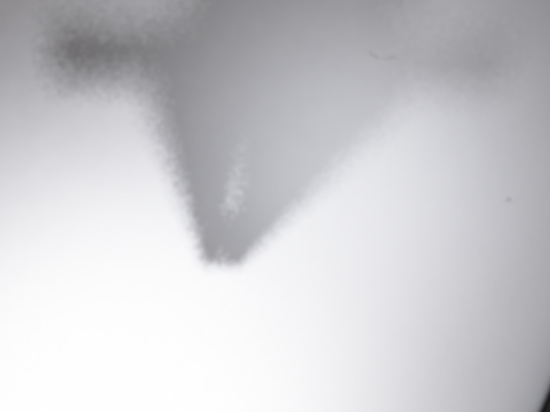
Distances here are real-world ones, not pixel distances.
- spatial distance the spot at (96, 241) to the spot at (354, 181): 0.09 metres
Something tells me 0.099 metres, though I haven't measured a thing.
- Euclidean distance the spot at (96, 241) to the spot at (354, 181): 0.09 metres
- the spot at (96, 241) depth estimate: 0.223 metres
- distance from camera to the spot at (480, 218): 0.241 metres
